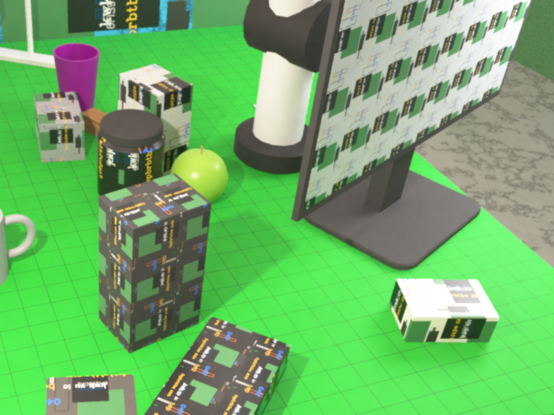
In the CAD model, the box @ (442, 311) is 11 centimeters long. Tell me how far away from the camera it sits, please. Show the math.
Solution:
Actual size ≈ 11.0 cm (given)
Opposite edges: (392, 310), (495, 310)
Size in the image = 495 - 392 = 103 px
Focal length ≈ 750 px
Distance = focal length * actual size / size in the image = 750 * 11.0 / 103 = 80.1 cm
